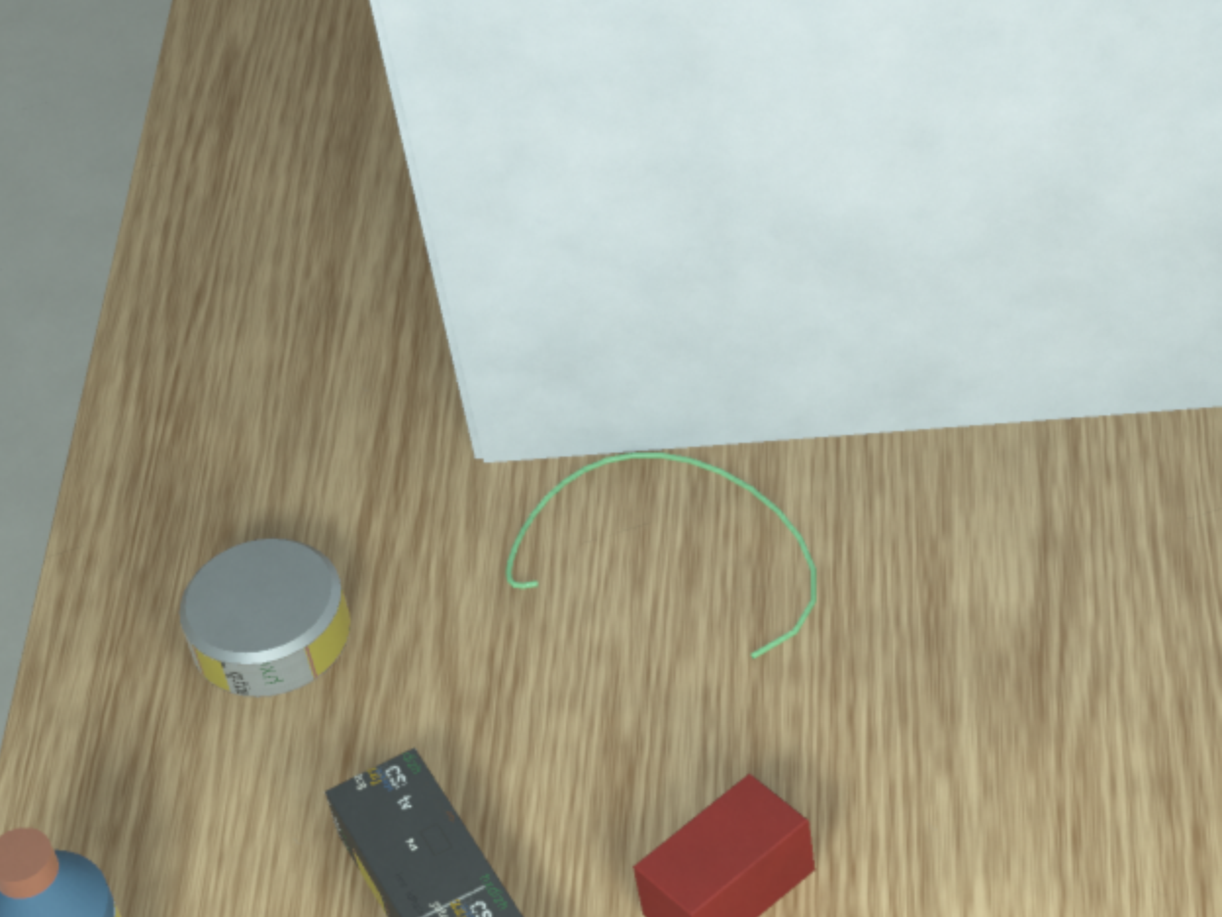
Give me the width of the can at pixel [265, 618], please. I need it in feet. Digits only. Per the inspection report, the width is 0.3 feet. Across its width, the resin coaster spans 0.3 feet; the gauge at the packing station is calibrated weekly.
0.3
